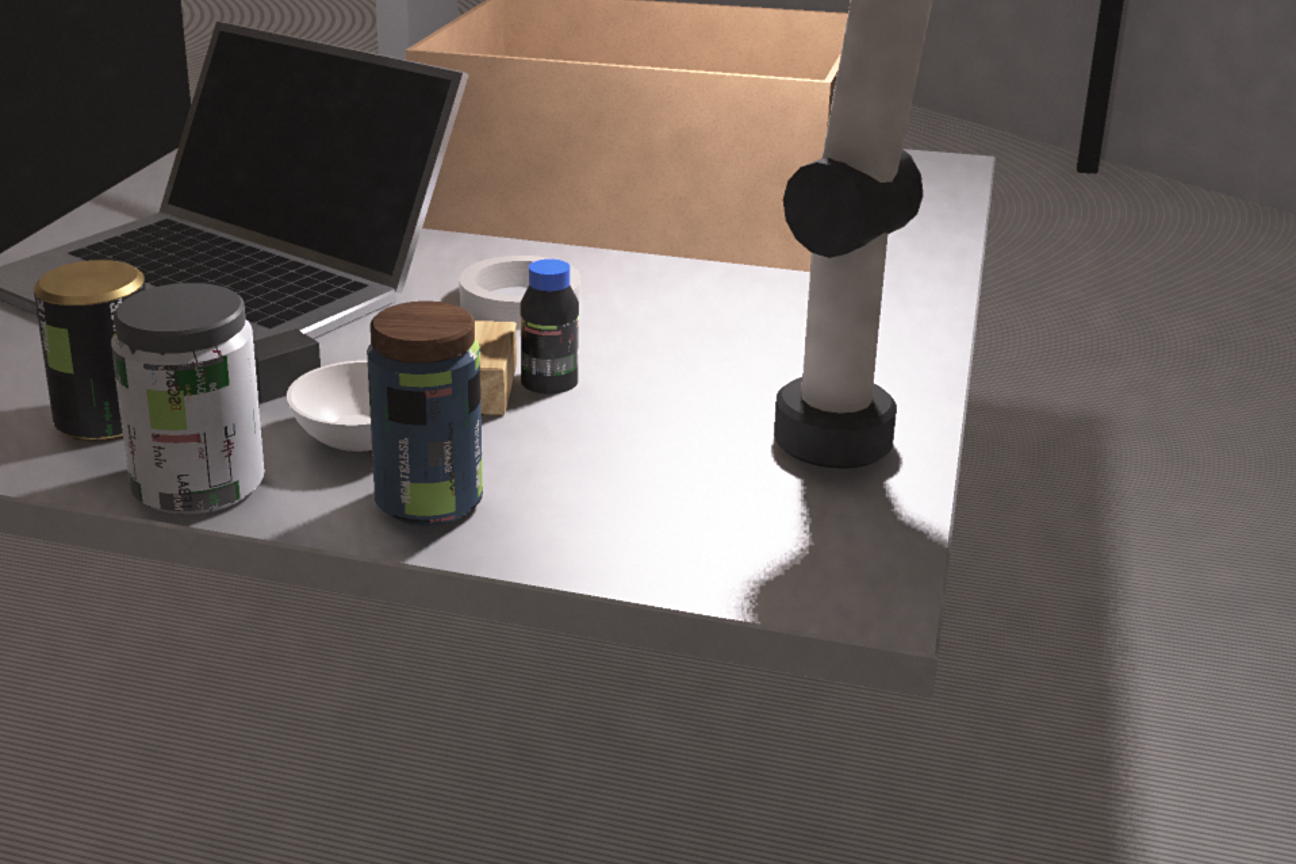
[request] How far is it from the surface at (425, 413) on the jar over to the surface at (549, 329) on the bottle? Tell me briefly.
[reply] It's about 8 inches.
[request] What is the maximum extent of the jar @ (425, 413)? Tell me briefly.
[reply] Maybe 5 inches.
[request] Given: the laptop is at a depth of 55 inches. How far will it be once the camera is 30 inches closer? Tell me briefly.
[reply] That comes to 25 inches.
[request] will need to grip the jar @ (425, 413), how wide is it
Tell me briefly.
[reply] 3 inches
